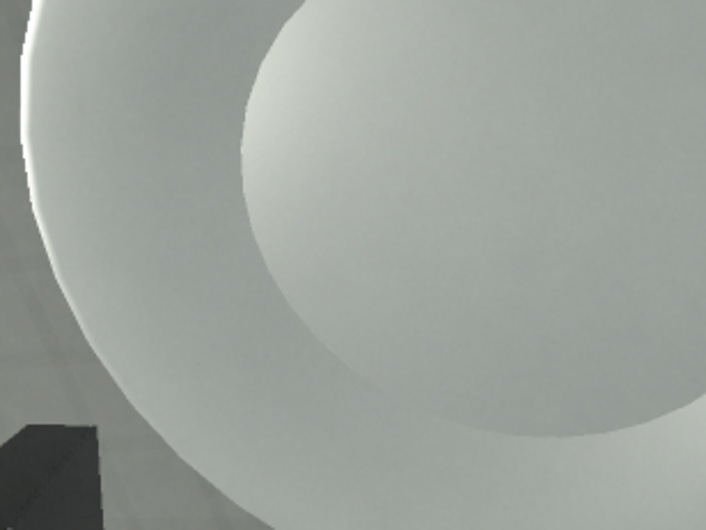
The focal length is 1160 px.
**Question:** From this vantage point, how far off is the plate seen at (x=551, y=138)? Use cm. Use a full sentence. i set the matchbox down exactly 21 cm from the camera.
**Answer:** The range from the camera to the plate seen at (x=551, y=138) is 27.3 cm.

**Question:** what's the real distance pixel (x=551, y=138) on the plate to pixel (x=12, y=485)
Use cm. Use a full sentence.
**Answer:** The Euclidean distance from pixel (x=551, y=138) on the plate to pixel (x=12, y=485) measures 17.1 cm.

